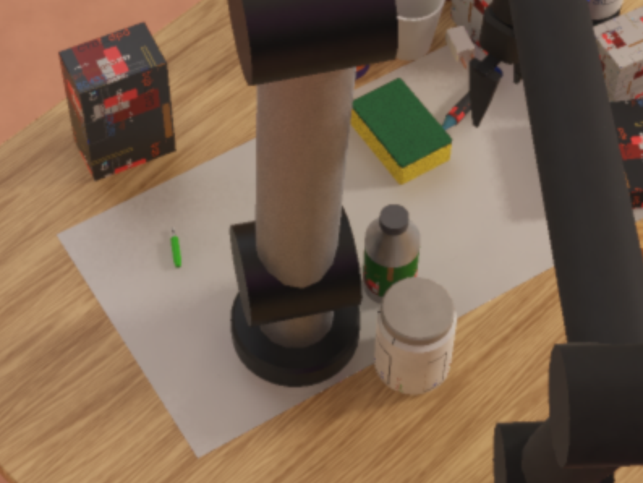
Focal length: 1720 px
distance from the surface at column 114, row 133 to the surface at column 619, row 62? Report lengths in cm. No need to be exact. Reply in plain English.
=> Estimated: 56 centimetres.
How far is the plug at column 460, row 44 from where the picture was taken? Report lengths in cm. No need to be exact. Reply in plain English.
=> I'd estimate 199 centimetres.
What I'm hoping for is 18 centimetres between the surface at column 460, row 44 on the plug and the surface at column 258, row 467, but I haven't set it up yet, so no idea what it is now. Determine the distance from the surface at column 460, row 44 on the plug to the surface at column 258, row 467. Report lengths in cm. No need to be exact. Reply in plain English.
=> Somewhere around 57 centimetres.
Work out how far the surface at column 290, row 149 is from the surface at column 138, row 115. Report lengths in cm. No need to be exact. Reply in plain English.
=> I get 48 centimetres.
